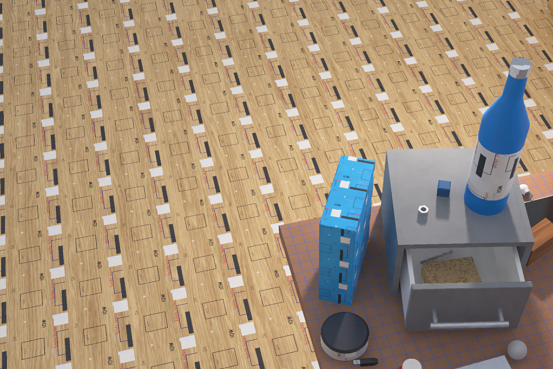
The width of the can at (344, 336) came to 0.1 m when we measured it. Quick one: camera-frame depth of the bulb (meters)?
~1.87 m

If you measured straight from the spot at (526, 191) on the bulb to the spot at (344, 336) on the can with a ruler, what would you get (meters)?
~0.63 m

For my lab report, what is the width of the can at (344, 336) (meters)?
0.1 m

